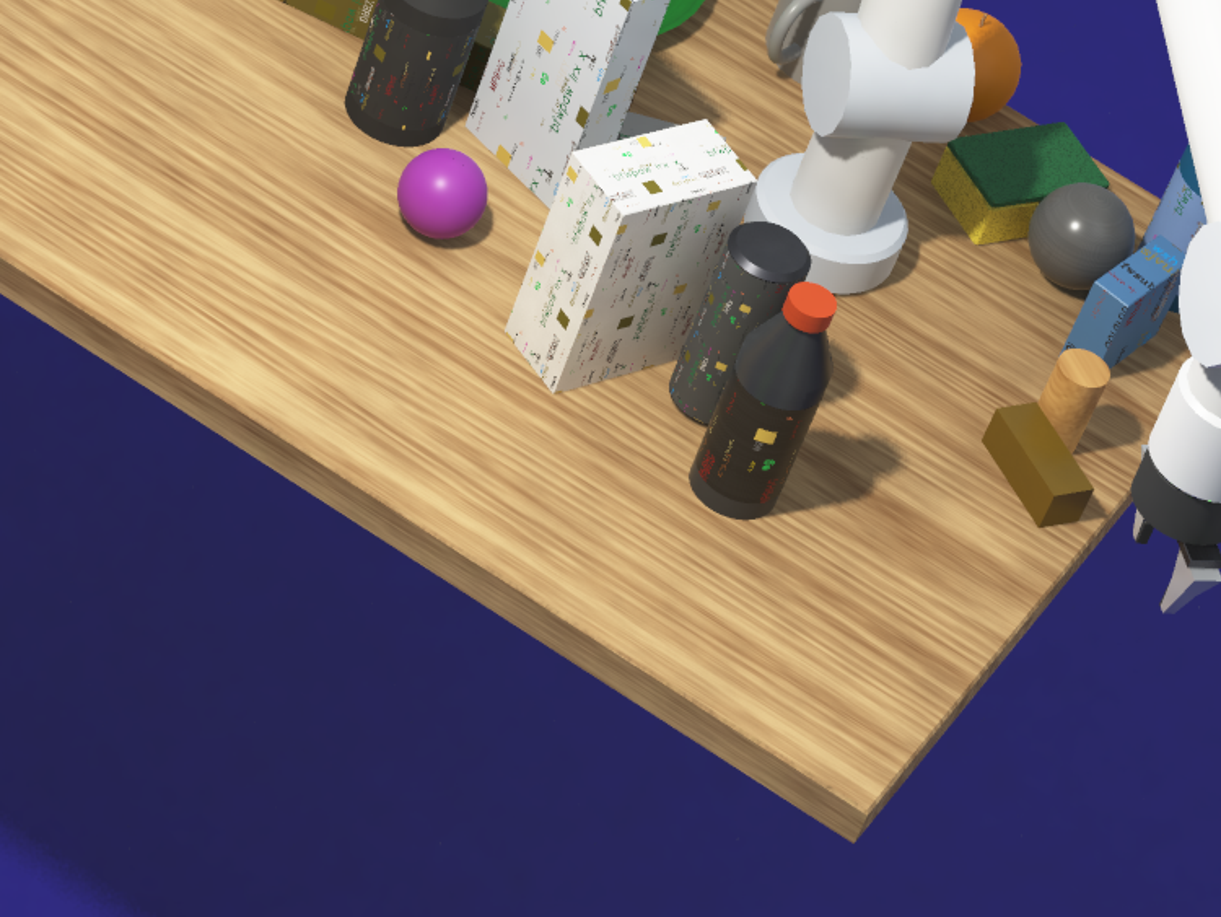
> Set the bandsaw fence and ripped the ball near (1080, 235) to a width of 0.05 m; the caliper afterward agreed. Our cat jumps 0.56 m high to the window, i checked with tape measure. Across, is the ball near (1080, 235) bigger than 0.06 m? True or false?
False.
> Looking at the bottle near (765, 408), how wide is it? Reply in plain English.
Edge to edge, the bottle near (765, 408) spans 0.04 m.
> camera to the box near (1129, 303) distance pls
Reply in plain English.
The range from the camera to the box near (1129, 303) is 2.48 m.
